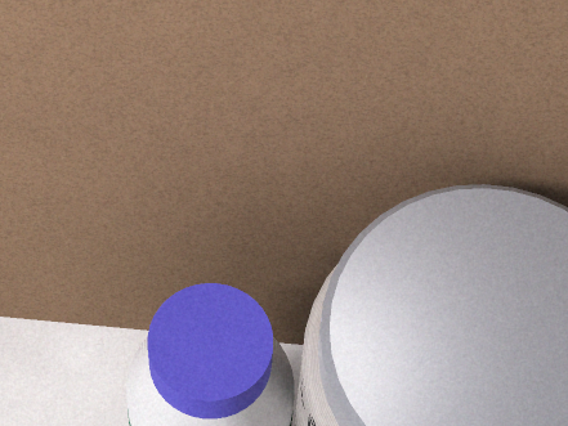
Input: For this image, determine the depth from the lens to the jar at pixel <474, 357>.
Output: ~445 mm
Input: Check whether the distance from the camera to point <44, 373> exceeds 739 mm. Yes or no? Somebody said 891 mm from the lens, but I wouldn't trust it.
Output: no
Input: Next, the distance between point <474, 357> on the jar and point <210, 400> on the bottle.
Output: ~64 mm
